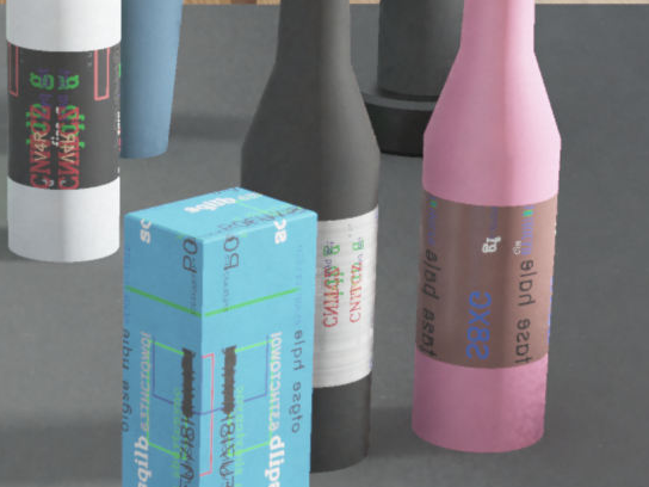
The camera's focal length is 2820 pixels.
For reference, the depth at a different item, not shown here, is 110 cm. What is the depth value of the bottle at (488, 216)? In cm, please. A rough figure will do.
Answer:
123 cm
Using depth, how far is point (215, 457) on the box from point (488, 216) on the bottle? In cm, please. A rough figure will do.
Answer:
30 cm
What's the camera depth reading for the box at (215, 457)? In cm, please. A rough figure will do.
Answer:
96 cm
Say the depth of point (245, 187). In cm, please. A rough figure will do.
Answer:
121 cm
